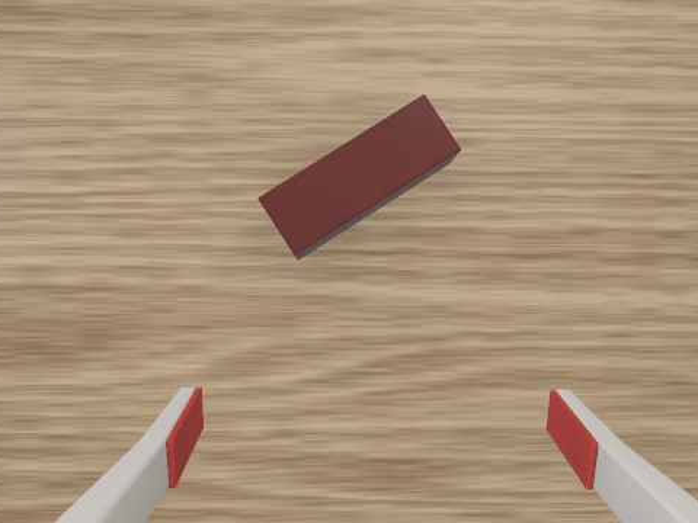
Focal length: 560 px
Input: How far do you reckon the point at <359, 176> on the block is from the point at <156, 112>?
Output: Roughly 13.9 centimeters.
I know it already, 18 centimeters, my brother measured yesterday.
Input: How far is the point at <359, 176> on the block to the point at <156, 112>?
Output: 18 centimeters.
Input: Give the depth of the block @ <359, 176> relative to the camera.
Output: Roughly 41 centimeters.
